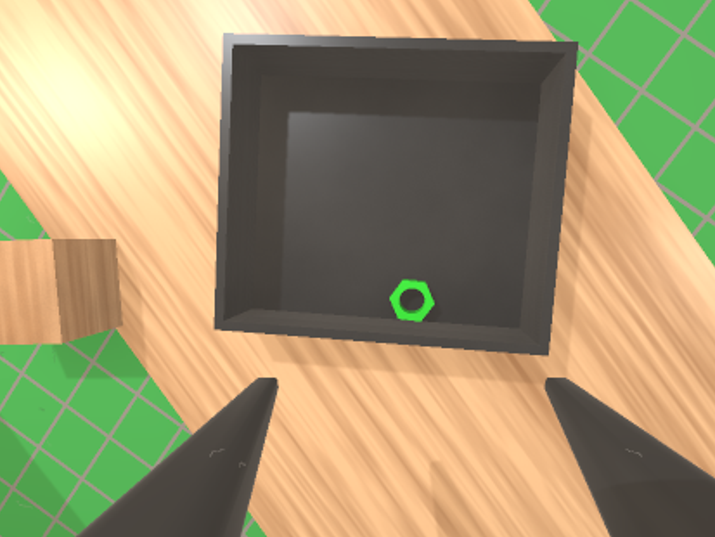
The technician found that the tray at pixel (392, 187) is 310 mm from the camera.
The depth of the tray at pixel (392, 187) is 310 mm.
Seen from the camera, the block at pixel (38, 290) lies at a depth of 281 mm.
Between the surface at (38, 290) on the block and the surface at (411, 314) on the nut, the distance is 211 mm.
